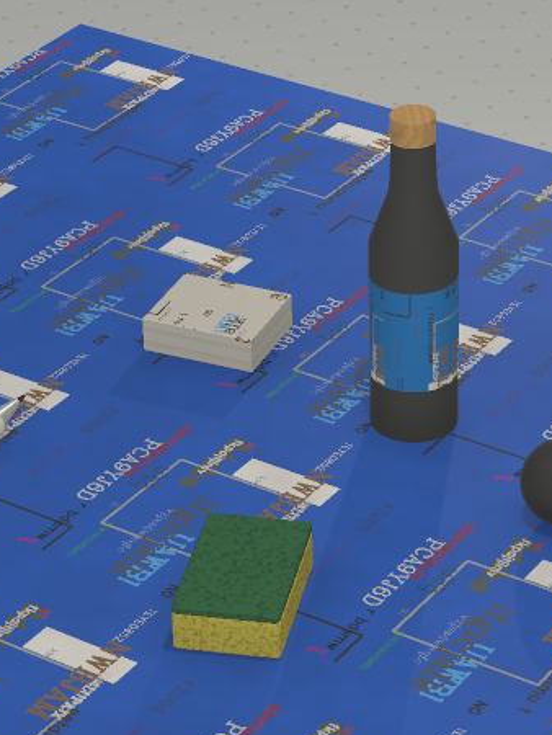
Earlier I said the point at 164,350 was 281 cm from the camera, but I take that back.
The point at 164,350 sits 211 cm from the camera.
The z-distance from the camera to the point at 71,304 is 218 cm.
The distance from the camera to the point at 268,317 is 210 cm.
